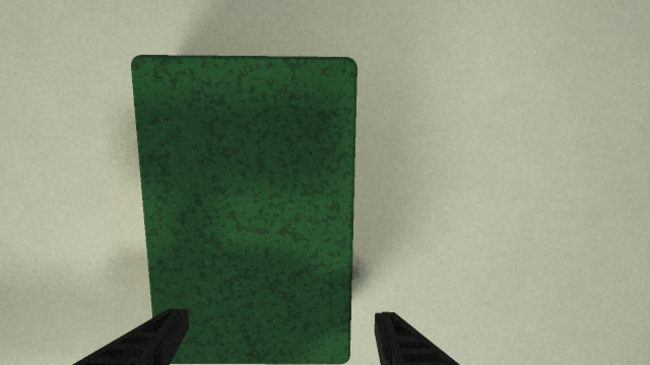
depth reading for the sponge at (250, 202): 14.6 centimeters
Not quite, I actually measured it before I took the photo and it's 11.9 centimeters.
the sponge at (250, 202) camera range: 11.9 centimeters
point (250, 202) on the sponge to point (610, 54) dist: 12.3 centimeters
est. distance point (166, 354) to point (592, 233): 14.5 centimeters
